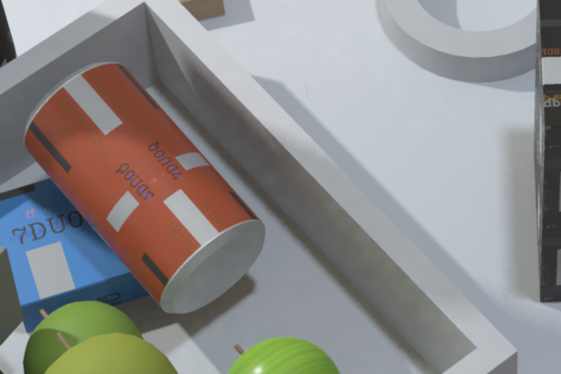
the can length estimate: 0.13 metres
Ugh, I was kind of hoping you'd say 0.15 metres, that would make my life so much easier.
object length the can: 0.13 metres
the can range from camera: 1.23 metres
